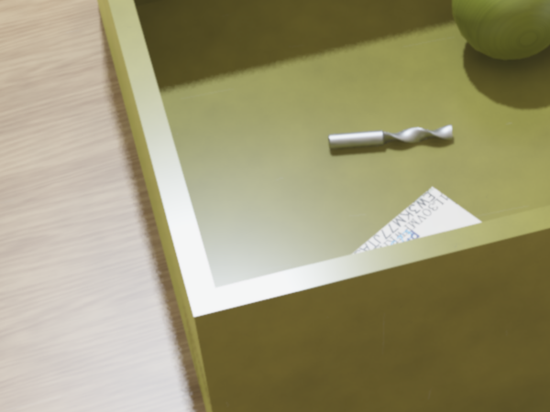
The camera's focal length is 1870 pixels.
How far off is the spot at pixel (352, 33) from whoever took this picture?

~124 cm

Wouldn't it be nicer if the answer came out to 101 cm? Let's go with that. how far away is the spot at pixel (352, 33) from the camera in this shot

~124 cm

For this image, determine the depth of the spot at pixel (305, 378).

~96 cm

